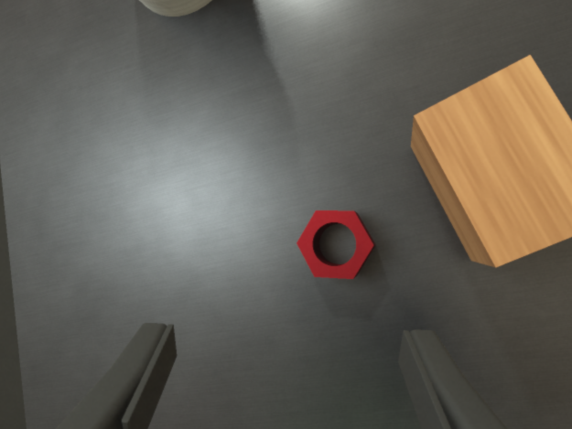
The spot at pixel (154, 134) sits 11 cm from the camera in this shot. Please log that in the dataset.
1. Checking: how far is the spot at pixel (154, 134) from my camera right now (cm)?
11
